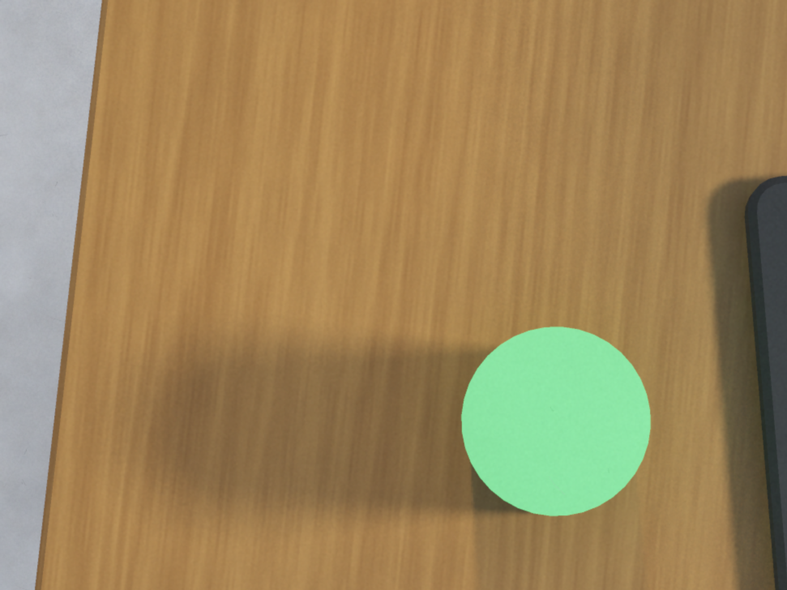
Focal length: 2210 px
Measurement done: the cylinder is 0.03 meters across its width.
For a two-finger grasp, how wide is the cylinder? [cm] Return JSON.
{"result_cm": 3}

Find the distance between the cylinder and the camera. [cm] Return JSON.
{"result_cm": 35.4}

